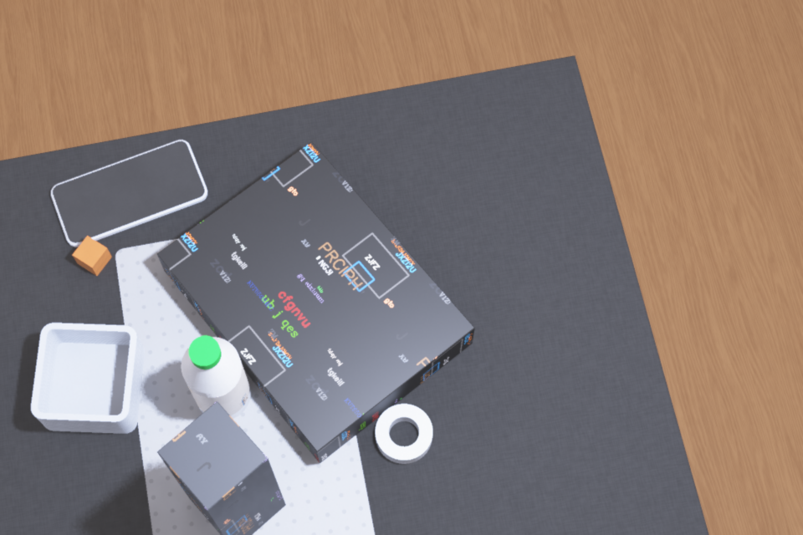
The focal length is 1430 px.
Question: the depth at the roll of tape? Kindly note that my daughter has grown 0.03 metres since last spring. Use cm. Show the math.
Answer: True size ≈ 5.8 cm
Edges: (375, 434), (432, 434)
Size in the image = 432 − 375 = 57 px
Depth = focal length × true size / size in the image = 1430 × 5.8 / 57 = 145.5 cm
